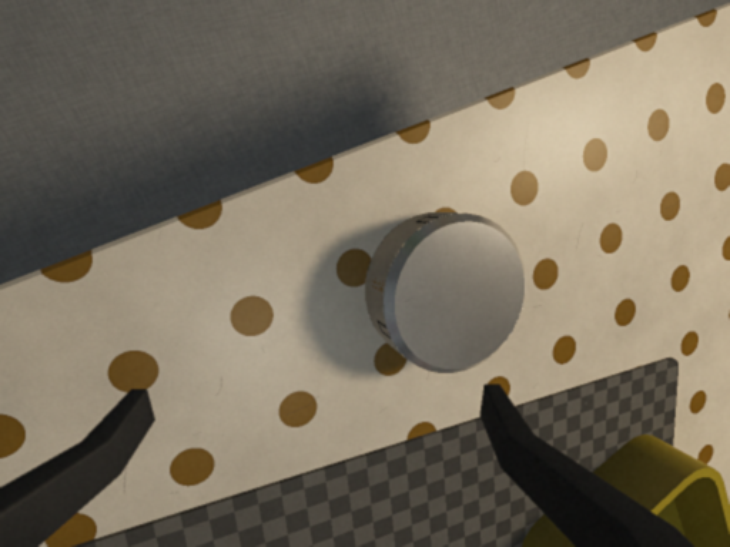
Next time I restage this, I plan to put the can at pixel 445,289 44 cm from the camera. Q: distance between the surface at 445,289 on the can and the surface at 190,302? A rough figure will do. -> Approx. 12 cm
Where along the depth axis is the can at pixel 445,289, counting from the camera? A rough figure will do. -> Approx. 20 cm
